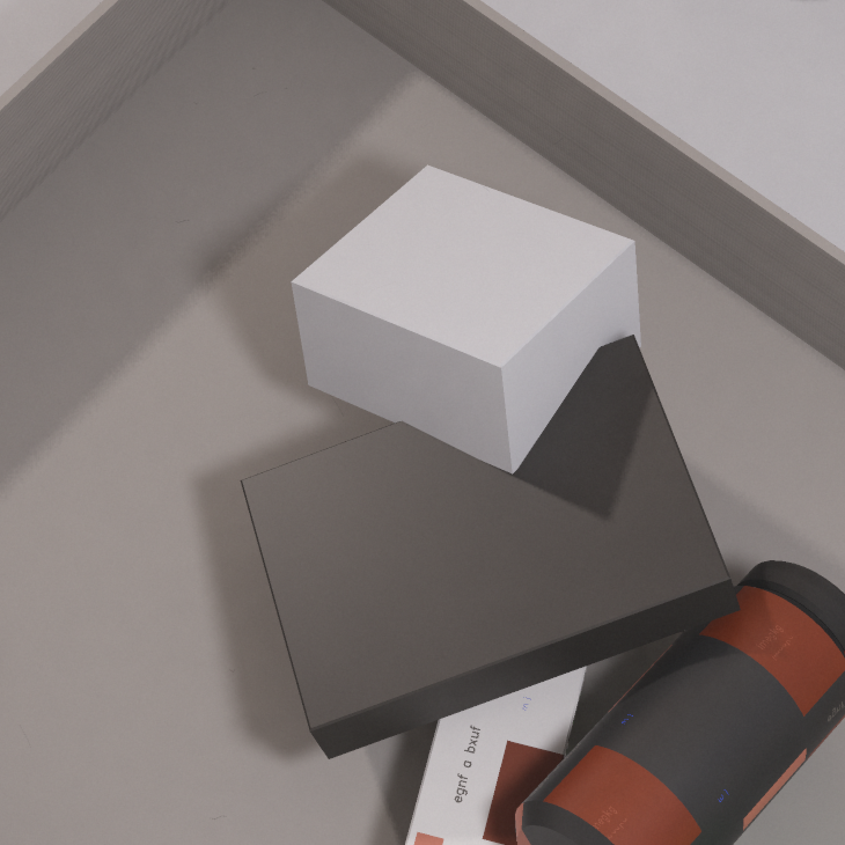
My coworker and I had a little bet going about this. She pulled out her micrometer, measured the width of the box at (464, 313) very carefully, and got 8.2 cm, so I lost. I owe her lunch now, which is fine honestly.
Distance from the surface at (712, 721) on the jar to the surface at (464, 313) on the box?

13.2 cm

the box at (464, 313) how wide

8.2 cm

